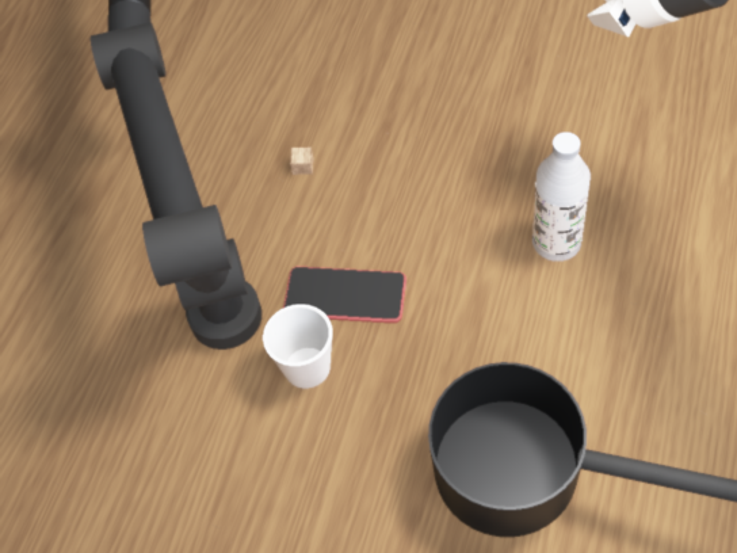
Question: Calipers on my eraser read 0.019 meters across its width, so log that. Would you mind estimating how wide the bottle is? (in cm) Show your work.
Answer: Distance from the camera ≈ 132.5 cm
Endpoints: (535, 194), (586, 199)
Apparent span = sqrt((586 - 535)^2 + (199 - 194)^2) = 51 px
Focal length ≈ 1110 px
True span = distance from the camera * apparent span / focal length = 132.5 * 51 / 1110 = 6.1 cm
